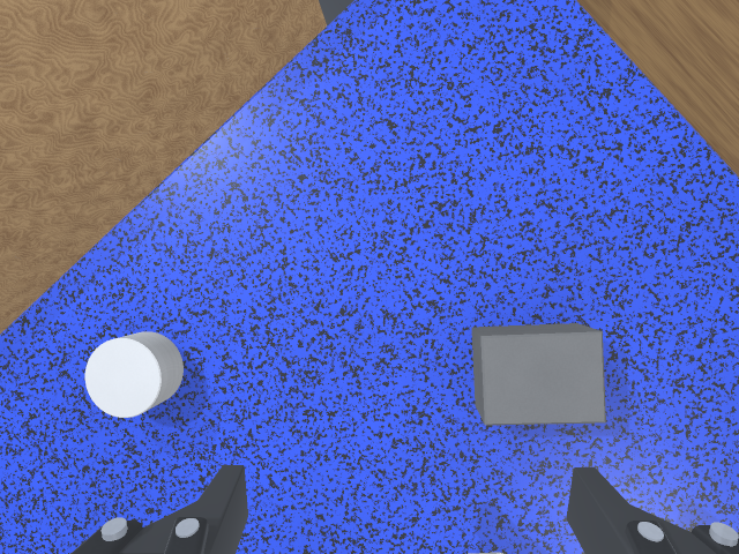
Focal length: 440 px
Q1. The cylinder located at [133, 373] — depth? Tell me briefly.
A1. About 0.211 metres from the camera.

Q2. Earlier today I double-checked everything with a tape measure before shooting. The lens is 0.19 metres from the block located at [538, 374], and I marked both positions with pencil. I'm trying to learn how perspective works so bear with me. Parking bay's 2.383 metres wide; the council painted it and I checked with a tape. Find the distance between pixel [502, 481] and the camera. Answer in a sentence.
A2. It's 0.222 metres away.

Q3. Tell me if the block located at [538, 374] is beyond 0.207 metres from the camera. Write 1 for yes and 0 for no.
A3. 0

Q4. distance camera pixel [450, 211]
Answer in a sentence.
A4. The camera is 0.221 metres from pixel [450, 211].

